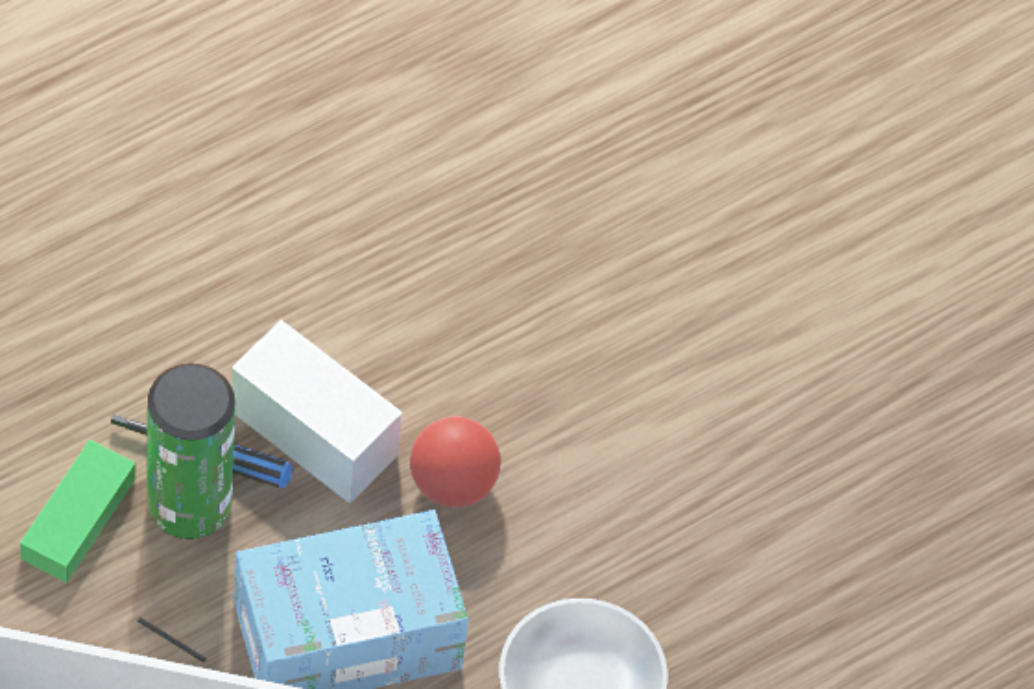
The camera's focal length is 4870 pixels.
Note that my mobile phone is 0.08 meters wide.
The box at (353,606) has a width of 0.13 meters.
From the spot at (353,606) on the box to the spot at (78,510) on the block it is 0.2 meters.
